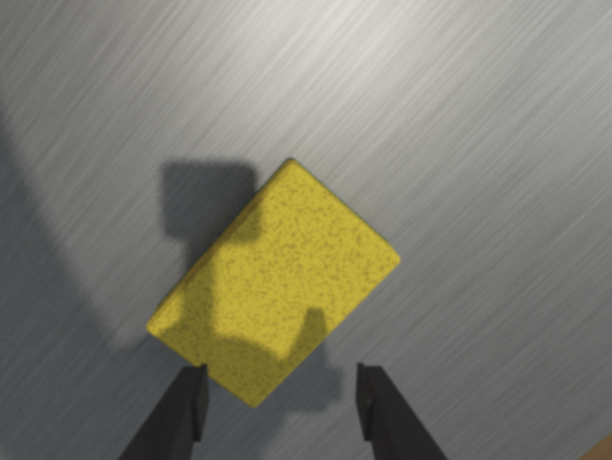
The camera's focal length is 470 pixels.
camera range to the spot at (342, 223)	21 centimeters
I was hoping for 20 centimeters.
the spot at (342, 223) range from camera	21 centimeters
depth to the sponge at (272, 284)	22 centimeters
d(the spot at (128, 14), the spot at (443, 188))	17 centimeters
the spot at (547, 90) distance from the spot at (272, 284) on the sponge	16 centimeters
